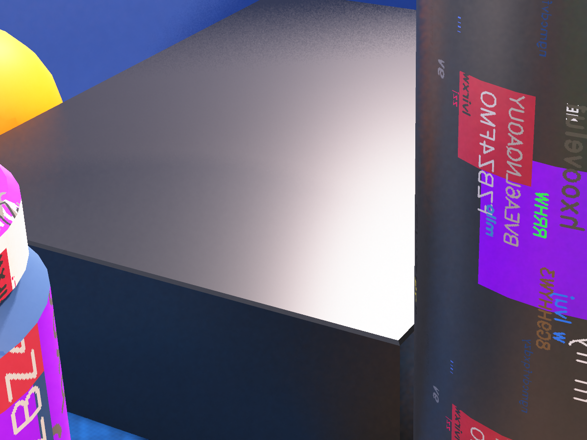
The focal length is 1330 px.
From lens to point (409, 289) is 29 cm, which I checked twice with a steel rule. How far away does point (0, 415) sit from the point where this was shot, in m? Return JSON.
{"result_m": 0.204}

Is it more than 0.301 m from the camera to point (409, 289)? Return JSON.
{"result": false}

